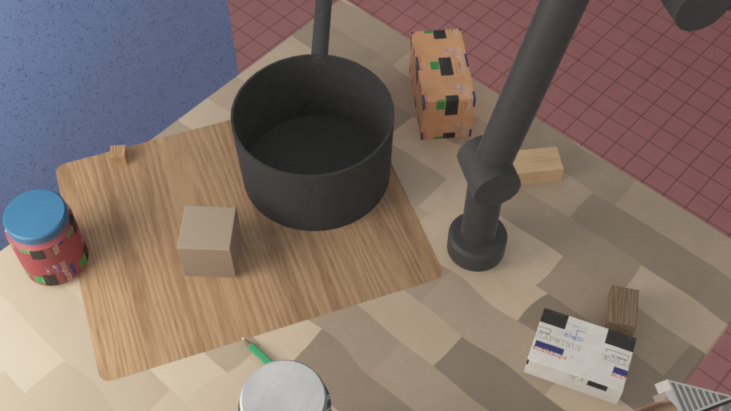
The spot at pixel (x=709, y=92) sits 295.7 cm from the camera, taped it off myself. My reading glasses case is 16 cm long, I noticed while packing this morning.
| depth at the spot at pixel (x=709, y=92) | 295.7 cm |
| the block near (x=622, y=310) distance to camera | 137.5 cm |
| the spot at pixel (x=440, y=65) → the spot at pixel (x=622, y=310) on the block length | 49.9 cm |
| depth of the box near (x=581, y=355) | 132.4 cm |
